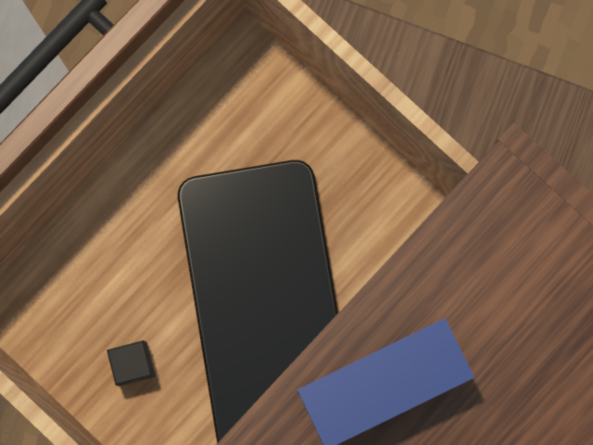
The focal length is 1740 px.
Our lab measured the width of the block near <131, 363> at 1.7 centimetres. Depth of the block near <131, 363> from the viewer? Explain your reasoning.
Physical span = 1.7 cm (your figure)
Opposite edges: (111, 368), (150, 358)
Span in the image = √((150 − 111)² + (368 − 358)²) = 40 px
Depth = focal length × physical span ÷ span in the image = 1740 × 1.7 ÷ 40 = 74.0 cm
